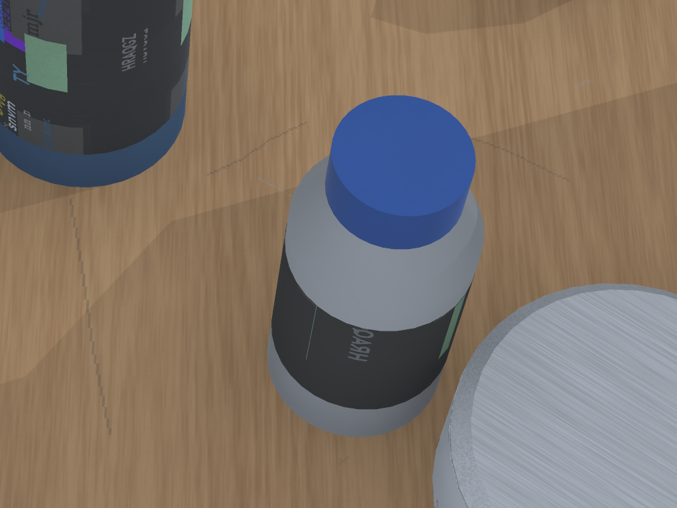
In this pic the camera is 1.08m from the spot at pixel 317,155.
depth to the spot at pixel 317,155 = 1.08m
